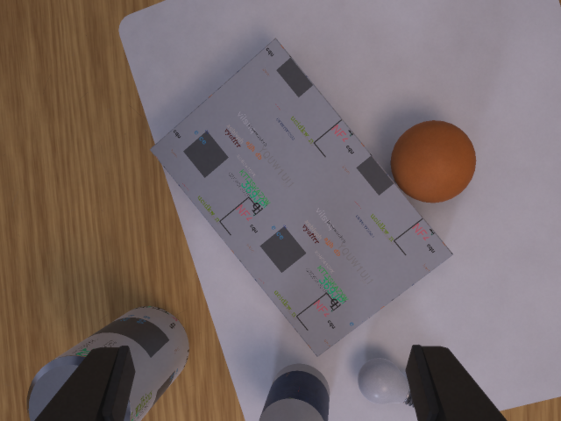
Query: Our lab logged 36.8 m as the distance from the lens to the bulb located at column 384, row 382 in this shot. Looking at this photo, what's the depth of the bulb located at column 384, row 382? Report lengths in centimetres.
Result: It looks closer to 36.8 cm, so I'd double-check that 36.8 m.
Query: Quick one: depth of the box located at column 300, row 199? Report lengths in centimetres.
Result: Roughly 35.8 cm from the viewpoint.
